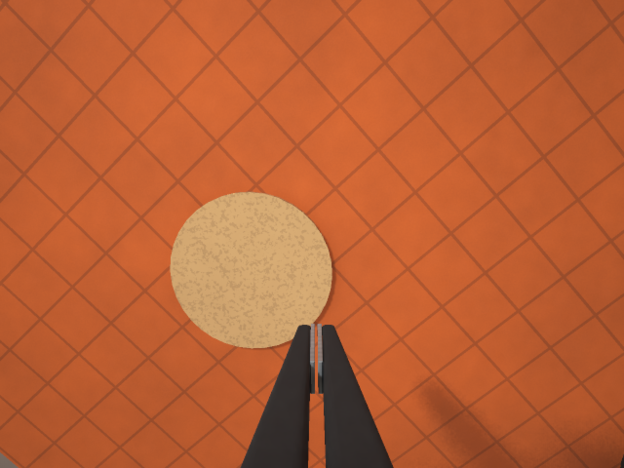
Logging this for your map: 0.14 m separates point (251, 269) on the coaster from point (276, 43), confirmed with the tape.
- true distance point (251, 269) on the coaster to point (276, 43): 0.14 m
